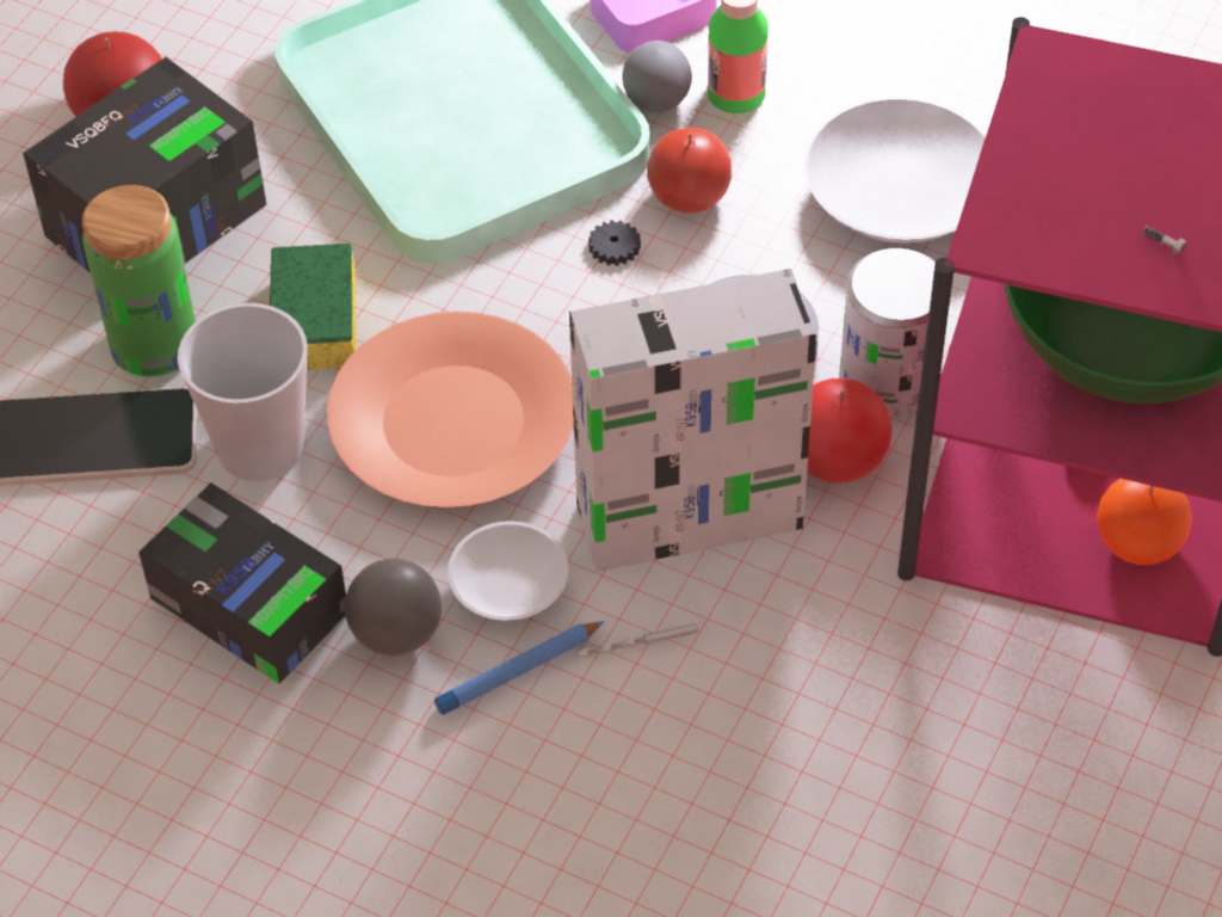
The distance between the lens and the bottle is 2.16 meters.
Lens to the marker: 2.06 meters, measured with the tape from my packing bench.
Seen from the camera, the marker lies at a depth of 2.06 meters.
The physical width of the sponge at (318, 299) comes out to 0.07 meters.
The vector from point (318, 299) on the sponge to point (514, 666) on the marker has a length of 0.38 meters.
